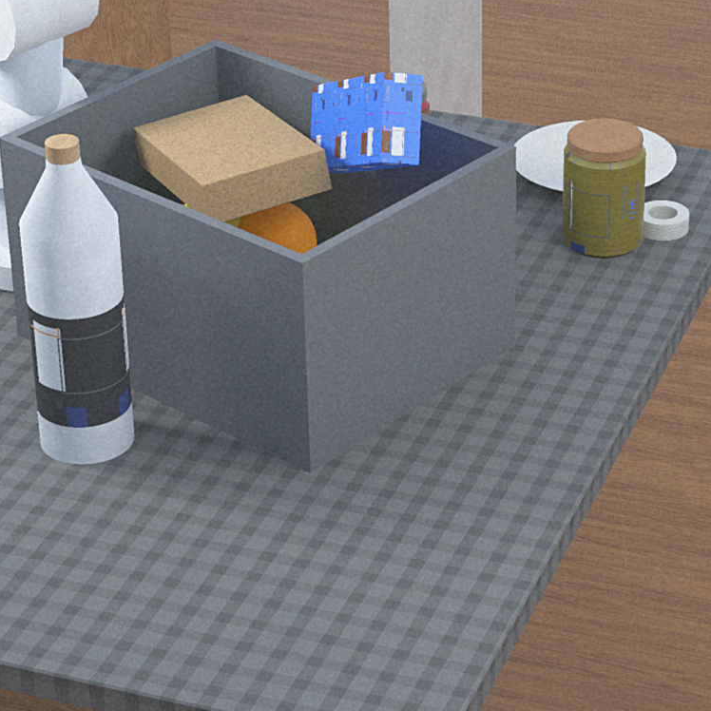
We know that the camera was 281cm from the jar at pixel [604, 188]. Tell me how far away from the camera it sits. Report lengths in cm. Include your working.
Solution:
Distance = 281.0 cm (given)
So the depth is 281.0 cm.
